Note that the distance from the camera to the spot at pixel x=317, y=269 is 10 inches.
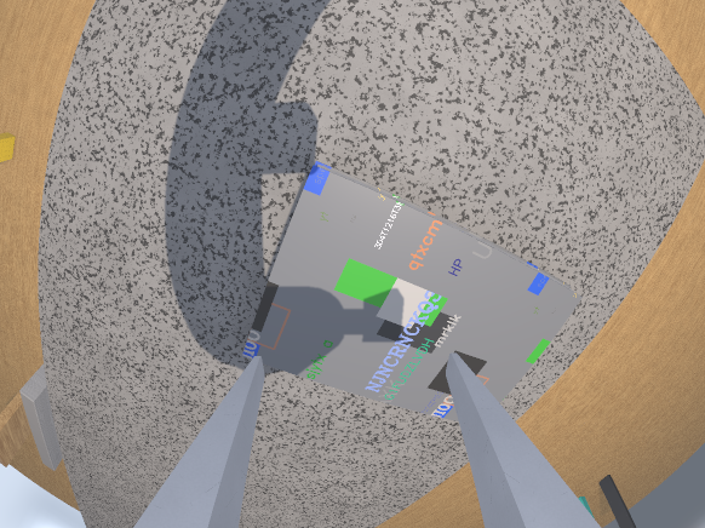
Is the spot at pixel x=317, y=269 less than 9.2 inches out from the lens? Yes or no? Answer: No.
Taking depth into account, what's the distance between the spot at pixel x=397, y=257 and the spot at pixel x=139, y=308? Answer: Roughly 9.8 inches.
